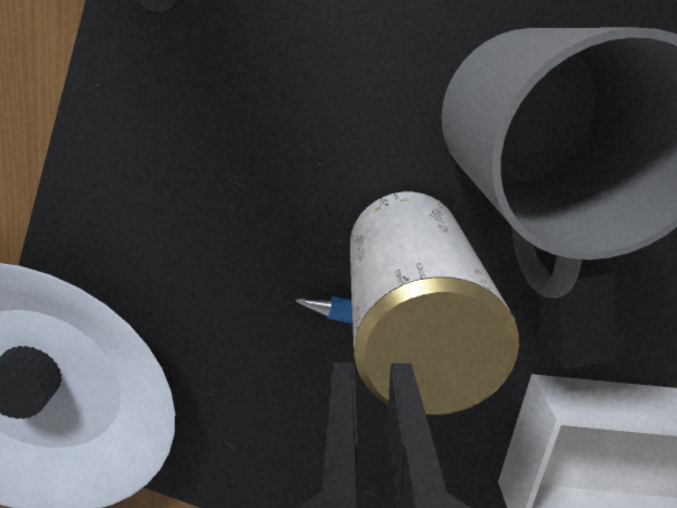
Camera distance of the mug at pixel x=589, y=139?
28.4 cm

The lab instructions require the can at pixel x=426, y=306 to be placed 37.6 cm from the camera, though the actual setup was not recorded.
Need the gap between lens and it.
19.8 cm

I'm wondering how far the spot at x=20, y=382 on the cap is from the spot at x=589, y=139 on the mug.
37.6 cm

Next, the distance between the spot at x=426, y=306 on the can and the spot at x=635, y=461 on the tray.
29.2 cm

